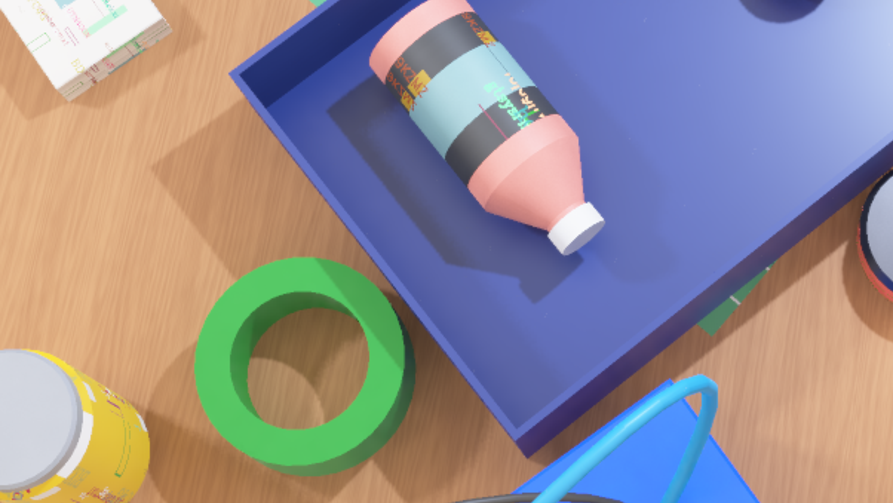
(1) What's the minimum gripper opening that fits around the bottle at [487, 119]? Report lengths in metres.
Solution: Around 0.06 m across.
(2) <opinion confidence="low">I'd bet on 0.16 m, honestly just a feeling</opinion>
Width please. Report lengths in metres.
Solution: 0.06 m or so.
